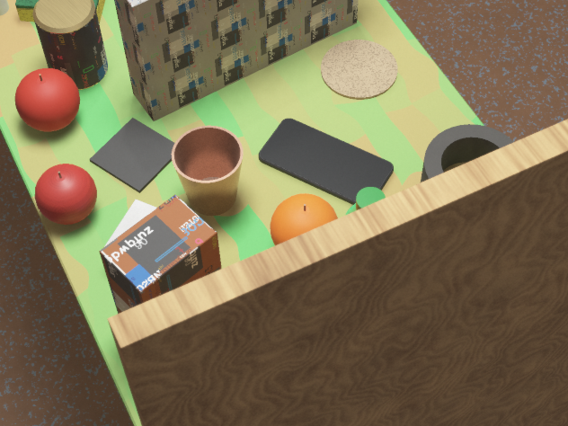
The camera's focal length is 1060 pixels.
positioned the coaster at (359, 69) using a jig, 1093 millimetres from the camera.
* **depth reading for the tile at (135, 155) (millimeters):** 1034
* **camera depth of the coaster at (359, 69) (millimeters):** 1093
